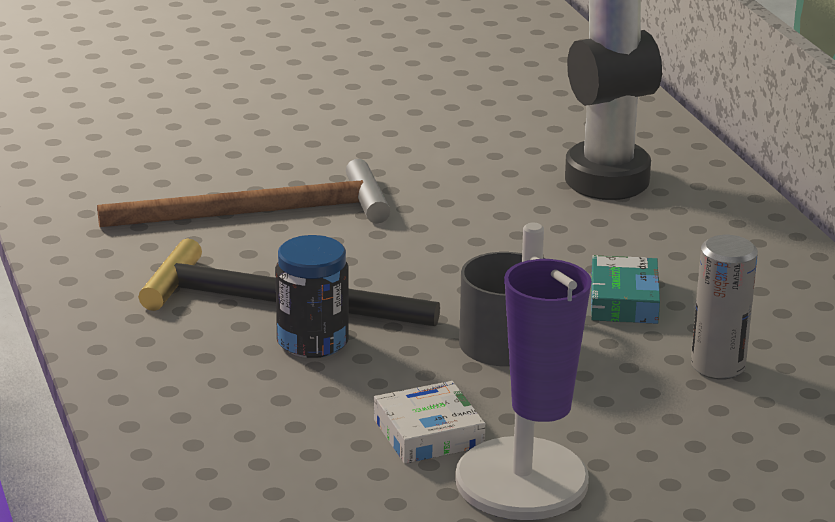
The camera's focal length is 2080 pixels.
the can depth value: 1.96 m
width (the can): 0.05 m
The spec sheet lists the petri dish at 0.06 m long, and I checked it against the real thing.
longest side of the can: 0.14 m
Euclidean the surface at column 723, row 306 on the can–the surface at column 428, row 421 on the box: 0.31 m
